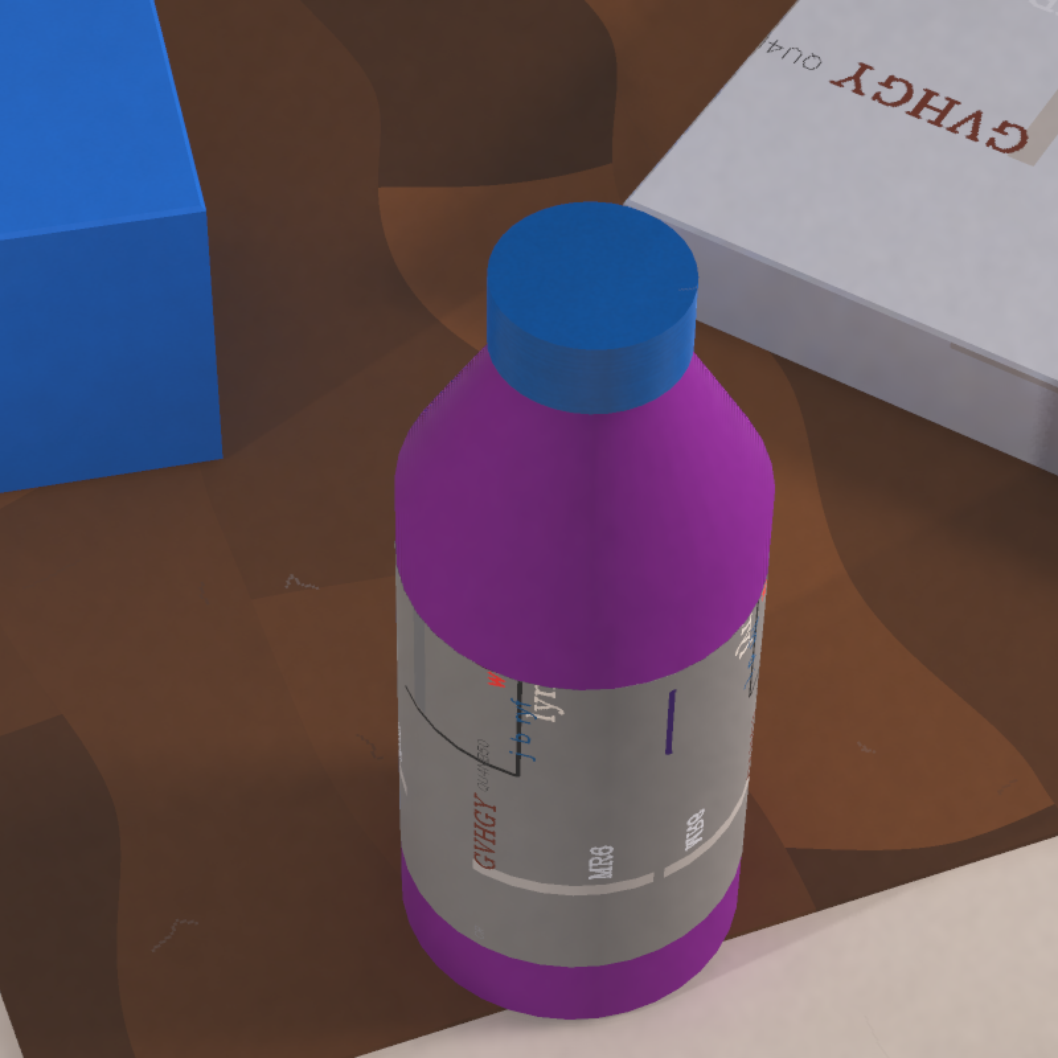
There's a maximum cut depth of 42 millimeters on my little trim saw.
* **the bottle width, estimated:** 55 millimeters
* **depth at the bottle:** 555 millimeters
